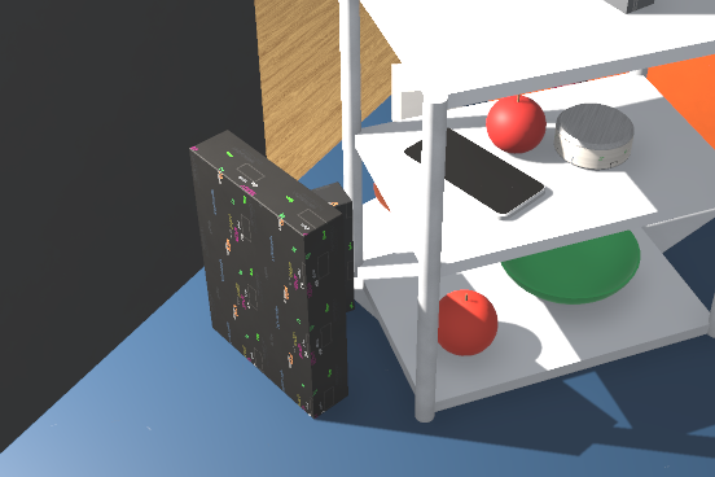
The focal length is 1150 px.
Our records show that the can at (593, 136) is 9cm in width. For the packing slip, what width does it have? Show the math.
Real size ≈ 9.0 cm (as stated)
There's nothing to calculate: the width is 9.0 cm.
